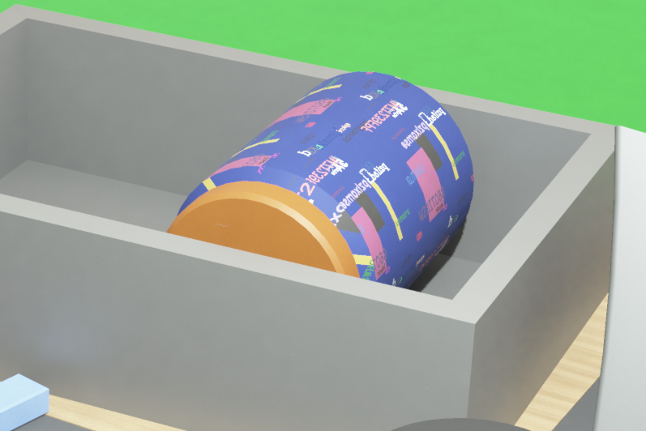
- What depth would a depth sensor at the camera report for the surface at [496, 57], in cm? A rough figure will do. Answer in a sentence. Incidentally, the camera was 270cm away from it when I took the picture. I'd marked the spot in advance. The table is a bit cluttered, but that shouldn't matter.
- It's 270cm.
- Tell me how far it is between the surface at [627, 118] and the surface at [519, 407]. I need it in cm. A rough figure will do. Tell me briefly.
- 191cm
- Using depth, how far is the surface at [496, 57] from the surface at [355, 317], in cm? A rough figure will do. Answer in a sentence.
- It comes to 210cm.
